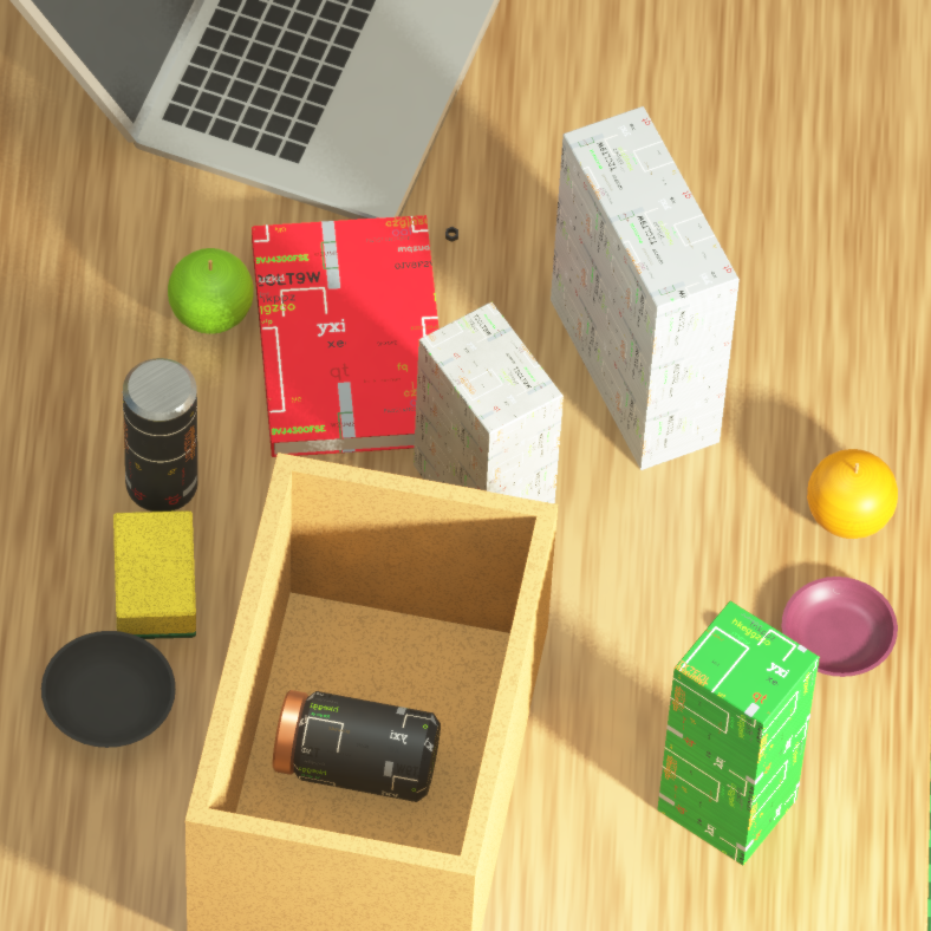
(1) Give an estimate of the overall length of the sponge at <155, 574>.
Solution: 9 cm
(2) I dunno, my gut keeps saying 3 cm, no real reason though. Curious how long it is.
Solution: 9 cm
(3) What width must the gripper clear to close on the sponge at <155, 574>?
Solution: 6 cm
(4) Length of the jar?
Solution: 11 cm
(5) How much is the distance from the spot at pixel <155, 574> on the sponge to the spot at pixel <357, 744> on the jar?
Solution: 21 cm
